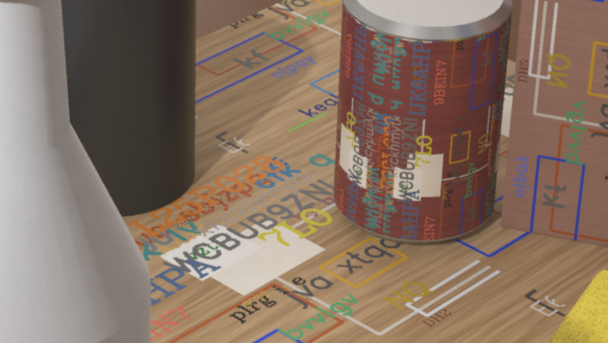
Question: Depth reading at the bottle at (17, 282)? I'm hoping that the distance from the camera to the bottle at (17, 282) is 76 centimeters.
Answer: The camera is 61.3 centimeters from the bottle at (17, 282).

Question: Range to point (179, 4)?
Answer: It's 98.8 centimeters away.

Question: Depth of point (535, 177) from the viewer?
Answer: Close to 100.9 centimeters.

